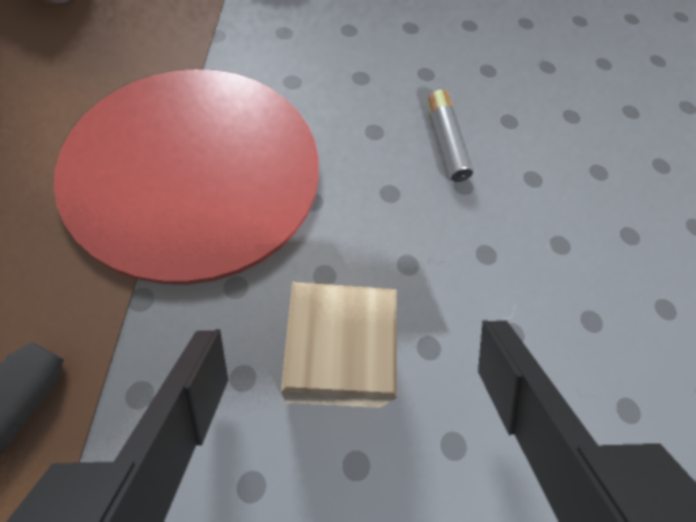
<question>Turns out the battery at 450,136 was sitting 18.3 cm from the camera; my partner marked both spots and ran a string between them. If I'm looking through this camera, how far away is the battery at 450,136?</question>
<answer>It's 18.3 cm.</answer>
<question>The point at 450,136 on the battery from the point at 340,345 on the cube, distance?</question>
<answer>11.1 cm</answer>
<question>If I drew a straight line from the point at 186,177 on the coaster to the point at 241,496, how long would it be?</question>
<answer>It comes to 11.7 cm.</answer>
